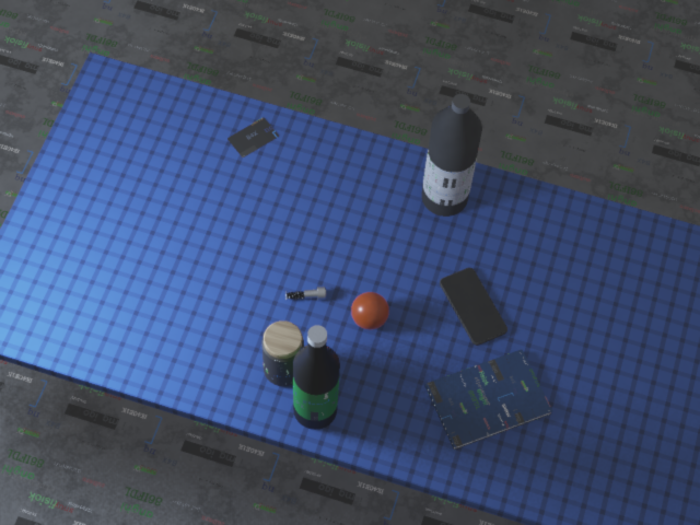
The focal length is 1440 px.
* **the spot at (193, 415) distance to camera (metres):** 2.48
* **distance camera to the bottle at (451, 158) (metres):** 2.5
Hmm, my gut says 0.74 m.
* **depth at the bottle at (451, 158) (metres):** 2.5
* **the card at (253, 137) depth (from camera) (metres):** 2.75
